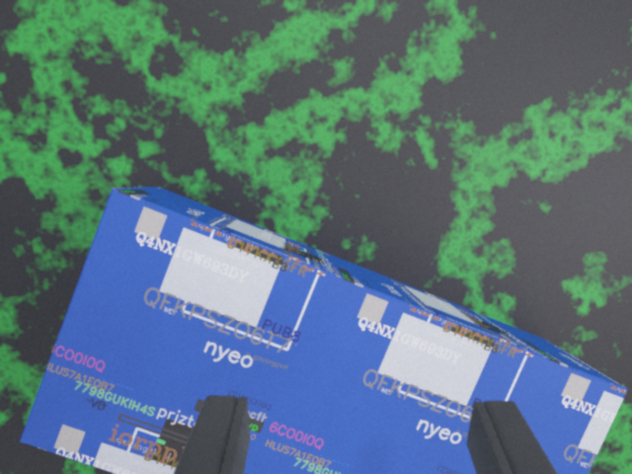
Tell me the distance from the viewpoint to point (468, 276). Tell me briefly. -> 28.1 cm, roughly.
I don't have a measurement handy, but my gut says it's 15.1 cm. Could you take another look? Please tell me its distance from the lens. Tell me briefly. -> Maybe 28.1 cm.
